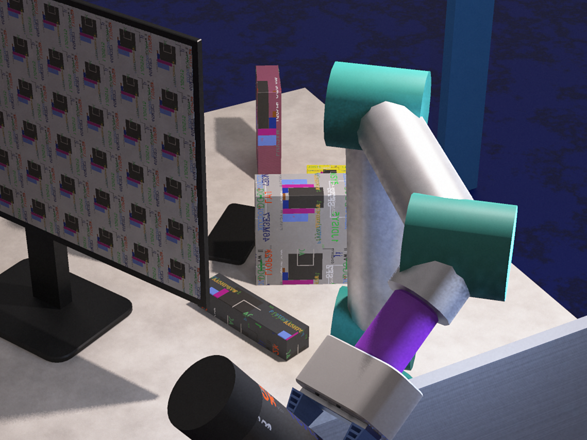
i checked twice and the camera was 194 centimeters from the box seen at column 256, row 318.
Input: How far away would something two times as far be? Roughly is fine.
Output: That comes to 388 centimeters.
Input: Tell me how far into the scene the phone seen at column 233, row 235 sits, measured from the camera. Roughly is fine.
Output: That's 217 centimeters.
